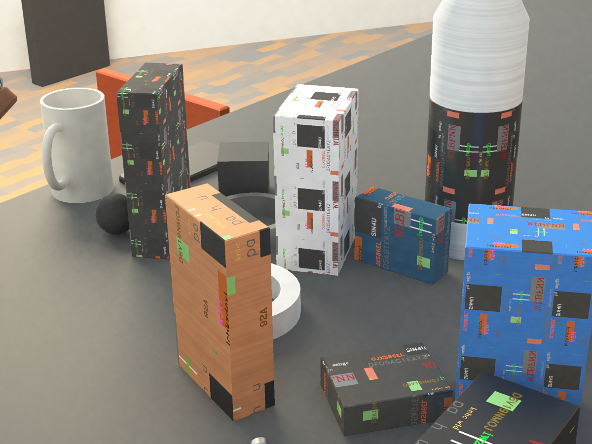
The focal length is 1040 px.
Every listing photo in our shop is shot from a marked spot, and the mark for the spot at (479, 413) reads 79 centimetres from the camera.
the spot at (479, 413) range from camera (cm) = 79
